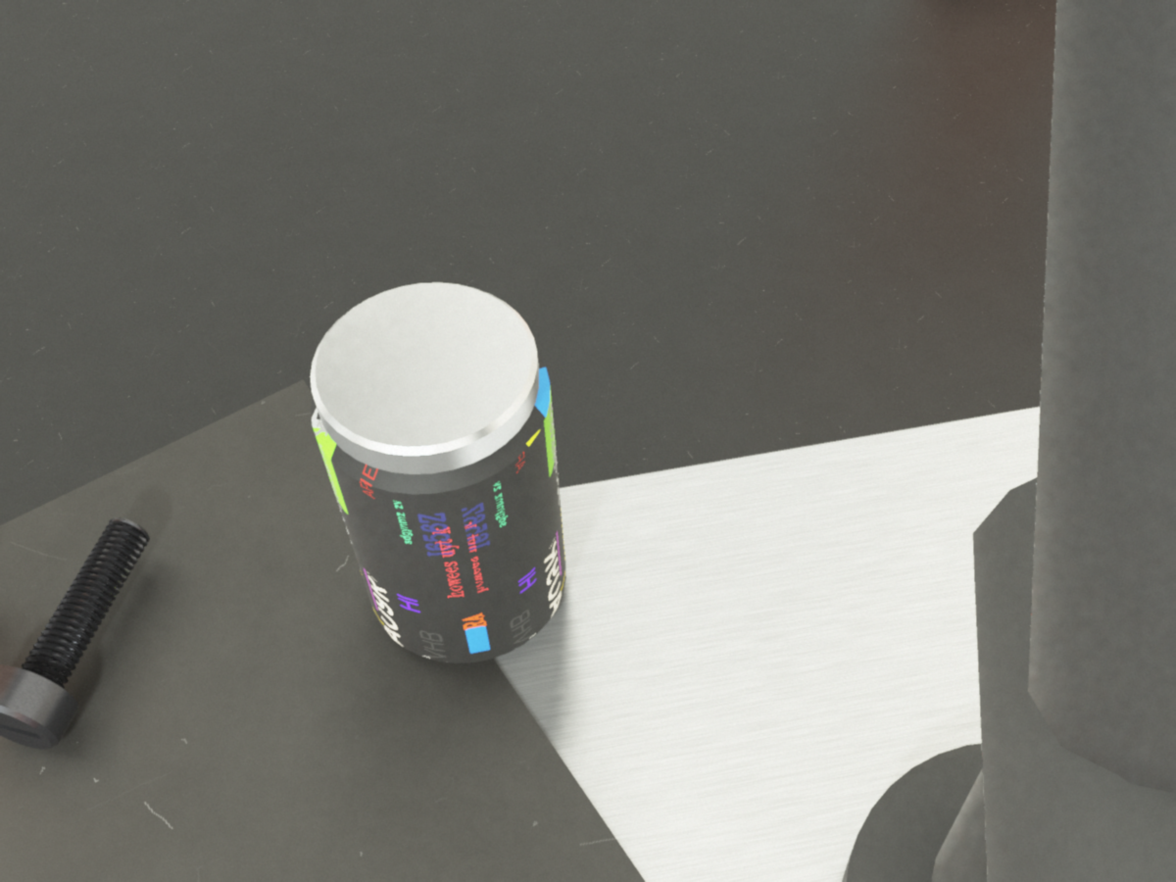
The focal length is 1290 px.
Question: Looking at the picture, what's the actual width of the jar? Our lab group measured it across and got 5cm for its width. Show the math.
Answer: Real span: about 5.0 cm (from the question)
Answer: 5.0 cm
